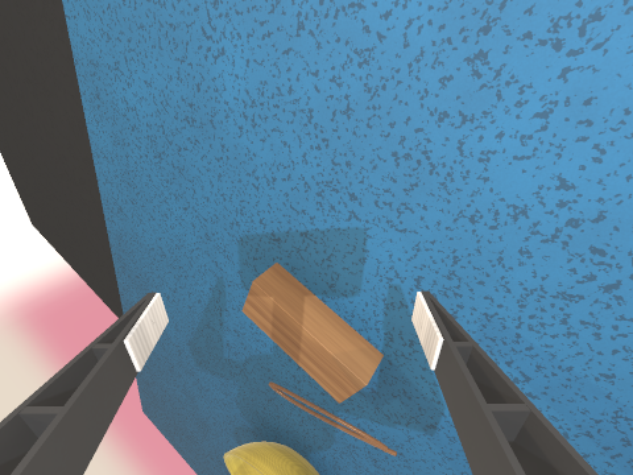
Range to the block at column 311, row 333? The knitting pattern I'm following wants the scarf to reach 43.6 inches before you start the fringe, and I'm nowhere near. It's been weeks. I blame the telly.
Close to 7.3 inches.
